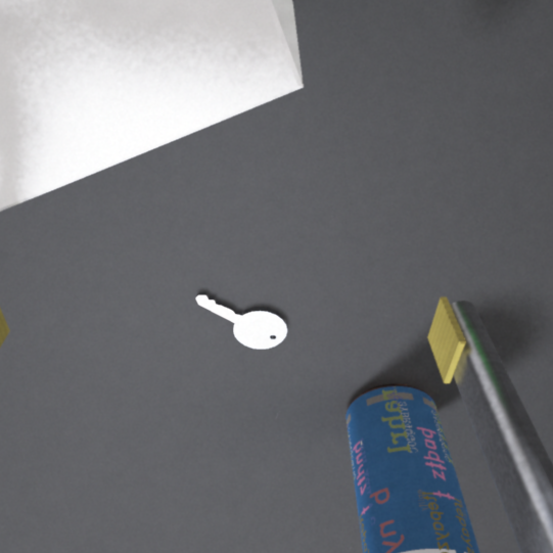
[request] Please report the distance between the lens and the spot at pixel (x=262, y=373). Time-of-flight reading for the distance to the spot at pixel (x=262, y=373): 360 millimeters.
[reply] 360 millimeters
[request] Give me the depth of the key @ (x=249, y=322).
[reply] ~319 millimeters
